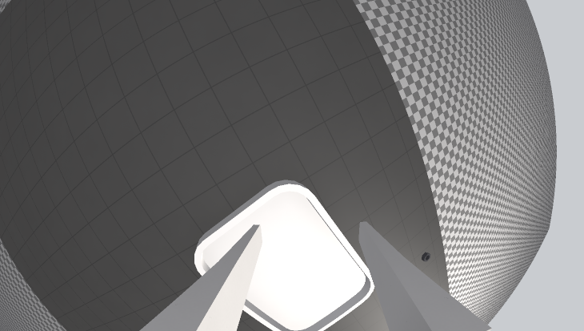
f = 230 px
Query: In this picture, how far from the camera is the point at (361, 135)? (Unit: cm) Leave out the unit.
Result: 22.8
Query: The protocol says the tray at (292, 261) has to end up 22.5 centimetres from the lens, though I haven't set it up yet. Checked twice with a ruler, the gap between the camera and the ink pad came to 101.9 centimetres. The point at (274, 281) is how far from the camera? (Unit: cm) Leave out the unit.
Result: 22.9
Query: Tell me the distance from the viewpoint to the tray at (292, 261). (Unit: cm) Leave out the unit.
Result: 23
